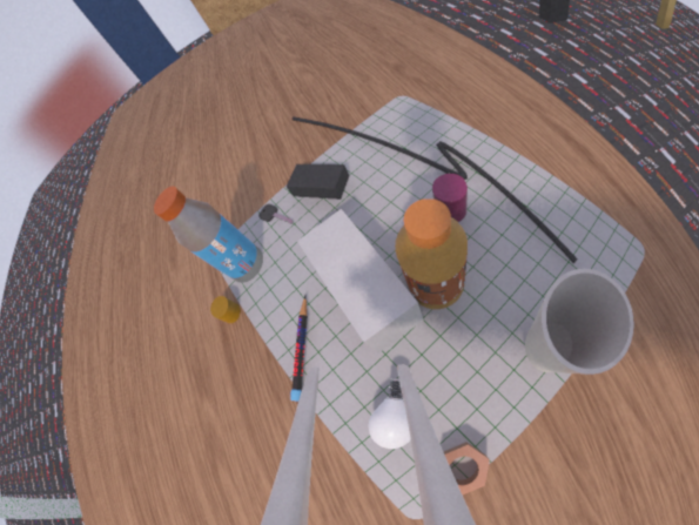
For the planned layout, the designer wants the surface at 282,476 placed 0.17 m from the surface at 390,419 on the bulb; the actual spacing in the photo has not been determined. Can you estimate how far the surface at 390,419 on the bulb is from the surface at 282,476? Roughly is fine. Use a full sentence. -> From the surface at 390,419 on the bulb to the surface at 282,476 it is 0.16 m.
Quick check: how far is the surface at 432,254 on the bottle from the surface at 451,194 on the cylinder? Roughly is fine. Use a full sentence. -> Taking depth into account, the surface at 432,254 on the bottle and the surface at 451,194 on the cylinder are 0.1 m apart.
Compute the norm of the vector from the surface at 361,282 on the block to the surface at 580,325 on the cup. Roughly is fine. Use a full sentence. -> The distance from the surface at 361,282 on the block to the surface at 580,325 on the cup is 0.19 m.
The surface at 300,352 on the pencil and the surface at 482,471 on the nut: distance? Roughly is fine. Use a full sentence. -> The vector from the surface at 300,352 on the pencil to the surface at 482,471 on the nut has a length of 0.19 m.
